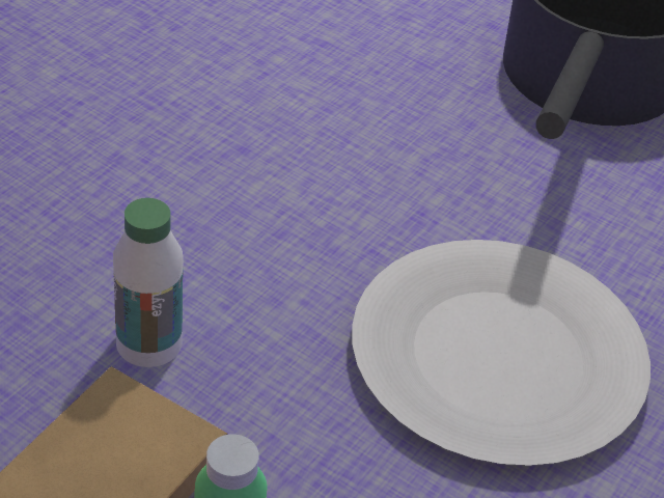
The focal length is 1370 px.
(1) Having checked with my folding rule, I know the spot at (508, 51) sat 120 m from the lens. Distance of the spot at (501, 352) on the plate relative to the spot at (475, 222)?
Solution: I'd say 14.2 centimeters.
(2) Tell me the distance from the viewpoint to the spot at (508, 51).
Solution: 120 m can't be right. It looks like about 123.1 centimeters.
